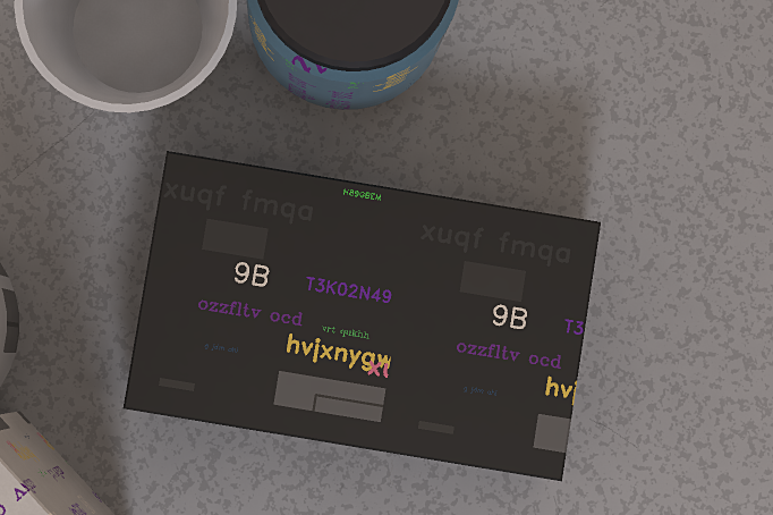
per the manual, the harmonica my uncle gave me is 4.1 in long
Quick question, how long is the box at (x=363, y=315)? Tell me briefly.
Estimated 6.3 in.
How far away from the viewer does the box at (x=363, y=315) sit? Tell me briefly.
The camera is 38.2 in from the box at (x=363, y=315).
